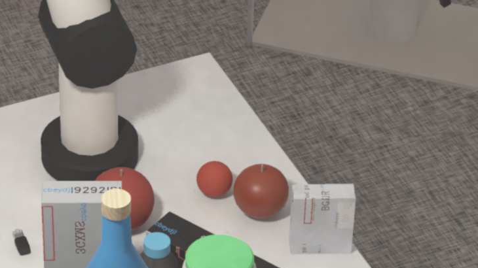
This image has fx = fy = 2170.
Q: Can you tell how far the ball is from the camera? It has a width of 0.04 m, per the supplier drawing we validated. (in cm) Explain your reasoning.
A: Actual size = 4.0 cm (as stated)
Endpoints: (196, 179), (232, 179)
Size in the image = 232 − 196 = 36 px
Depth = focal length × actual size / size in the image = 2170 × 4.0 / 36 = 241.1 cm
